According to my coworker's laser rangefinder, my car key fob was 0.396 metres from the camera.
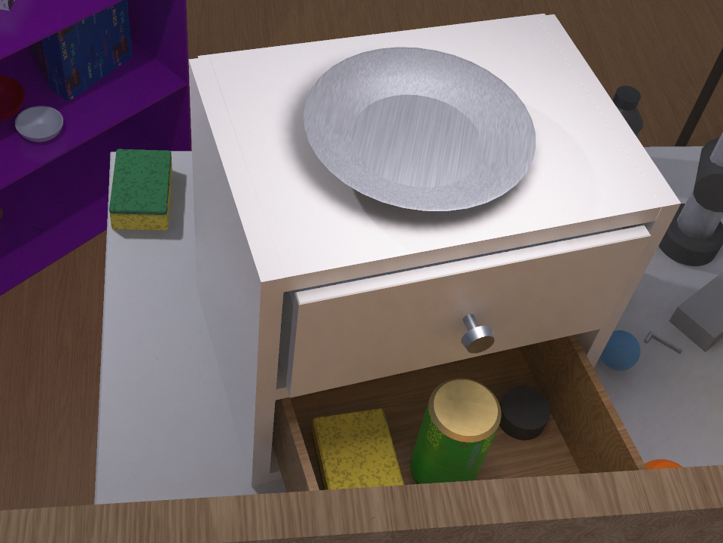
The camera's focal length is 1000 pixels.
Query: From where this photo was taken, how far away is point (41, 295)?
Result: 2.194 metres
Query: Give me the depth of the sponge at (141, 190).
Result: 1.155 metres
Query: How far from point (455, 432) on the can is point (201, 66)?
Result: 0.385 metres
